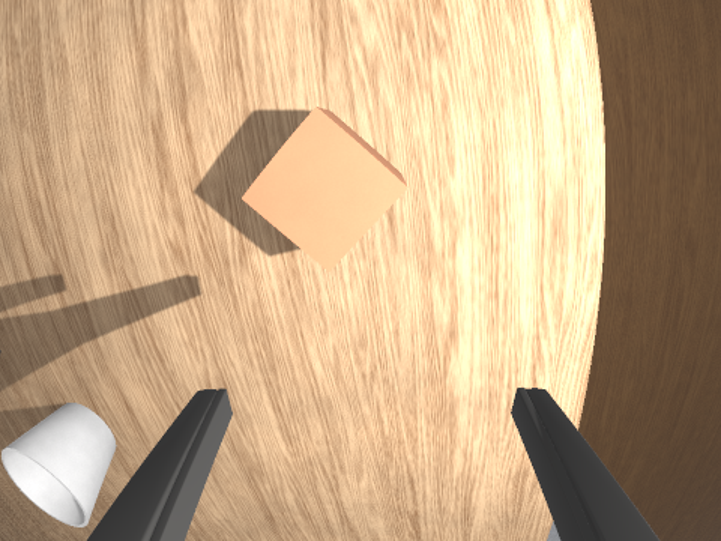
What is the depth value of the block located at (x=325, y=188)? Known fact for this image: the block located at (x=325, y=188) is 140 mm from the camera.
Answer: 140 mm
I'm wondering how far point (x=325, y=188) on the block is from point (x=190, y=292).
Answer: About 110 mm
